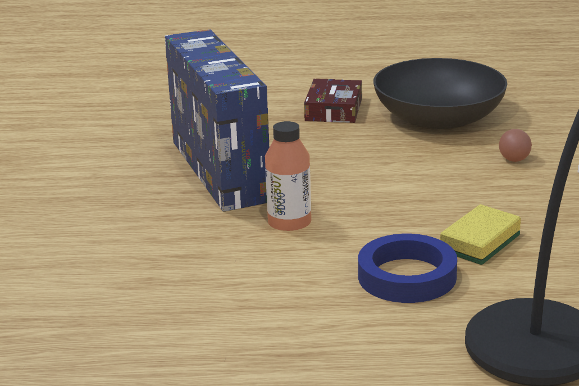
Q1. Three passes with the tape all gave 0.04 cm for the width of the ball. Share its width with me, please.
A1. About 0.04 m, going by the photo. Is 0.04 cm a typo?

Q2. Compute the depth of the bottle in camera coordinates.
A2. Approx. 1.34 m

